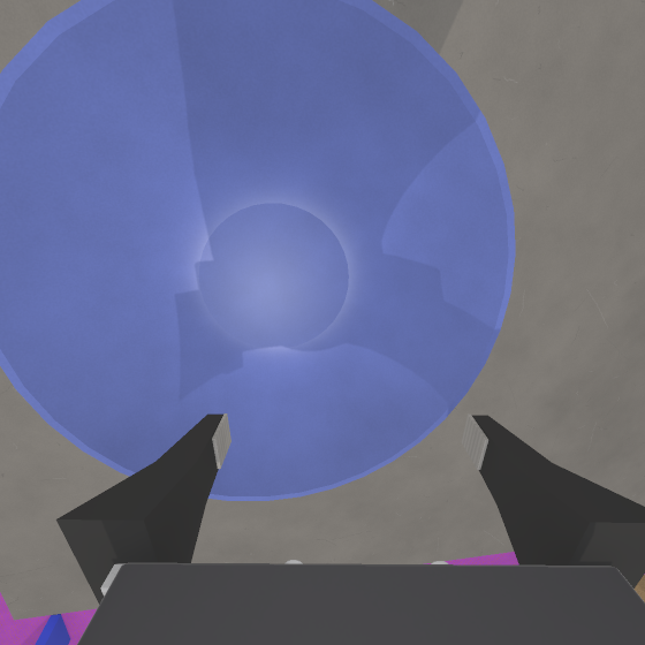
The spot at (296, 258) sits 6.1 inches from the camera.
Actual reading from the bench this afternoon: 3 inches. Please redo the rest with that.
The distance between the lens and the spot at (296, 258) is 3 inches.
